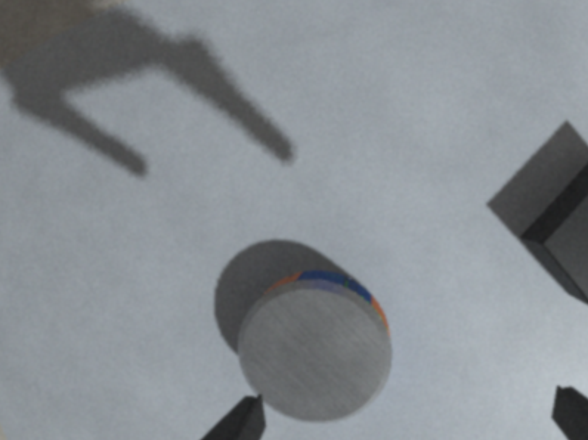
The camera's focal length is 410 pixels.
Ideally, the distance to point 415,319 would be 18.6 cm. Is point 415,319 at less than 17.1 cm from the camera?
No
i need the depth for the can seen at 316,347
20.6 cm
